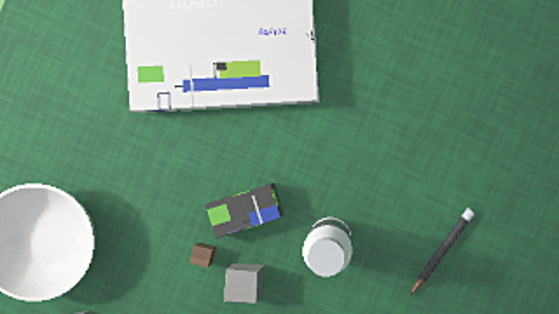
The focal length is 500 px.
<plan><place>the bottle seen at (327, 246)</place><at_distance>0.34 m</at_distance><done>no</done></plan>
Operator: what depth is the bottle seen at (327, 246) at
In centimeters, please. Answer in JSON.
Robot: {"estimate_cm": 40.9}
